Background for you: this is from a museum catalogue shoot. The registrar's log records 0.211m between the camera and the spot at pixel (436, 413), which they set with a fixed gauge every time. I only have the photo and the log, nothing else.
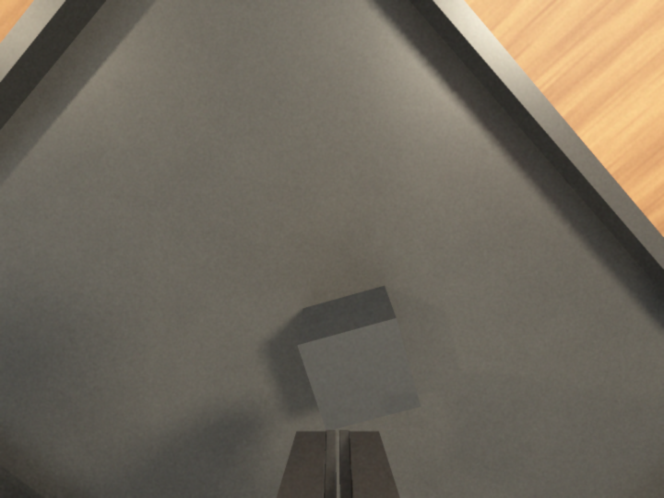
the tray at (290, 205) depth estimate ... 0.188m
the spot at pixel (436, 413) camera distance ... 0.211m
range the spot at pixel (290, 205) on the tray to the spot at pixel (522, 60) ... 0.103m
